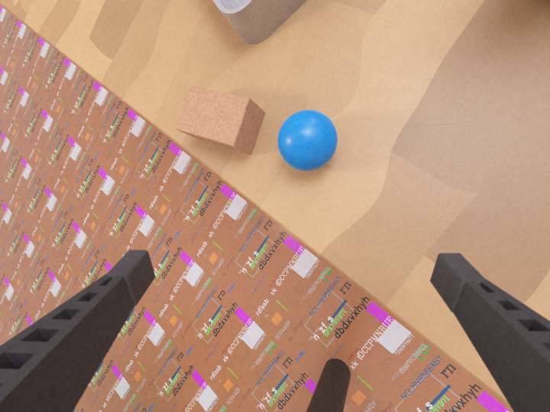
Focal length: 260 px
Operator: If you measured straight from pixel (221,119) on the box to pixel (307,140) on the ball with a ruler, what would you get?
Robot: Around 7.9 centimeters
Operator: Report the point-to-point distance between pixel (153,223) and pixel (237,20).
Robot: Around 121.9 centimeters
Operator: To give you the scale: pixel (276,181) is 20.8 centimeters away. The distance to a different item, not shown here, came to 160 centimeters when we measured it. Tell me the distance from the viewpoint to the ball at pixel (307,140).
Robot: Around 15.9 centimeters
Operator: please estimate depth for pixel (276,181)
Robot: 20.8 centimeters
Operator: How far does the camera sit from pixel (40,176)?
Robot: Around 158 centimeters
